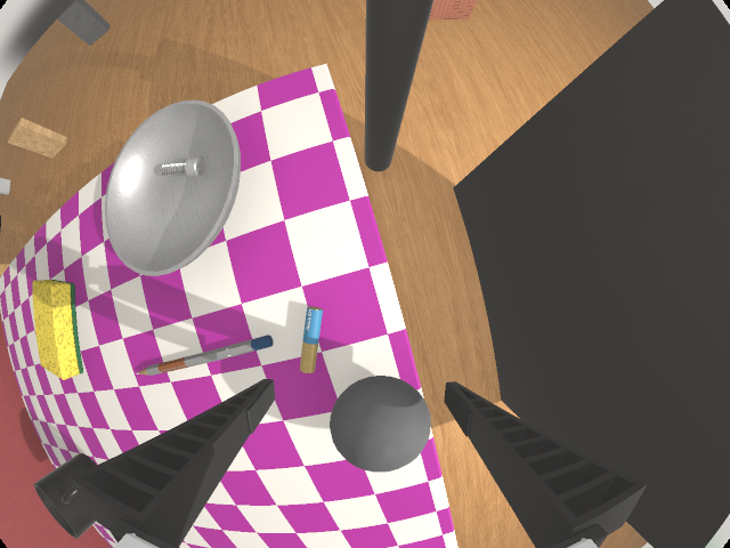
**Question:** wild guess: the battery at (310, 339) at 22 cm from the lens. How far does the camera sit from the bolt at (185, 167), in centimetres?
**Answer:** 16

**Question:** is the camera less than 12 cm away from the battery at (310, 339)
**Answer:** no

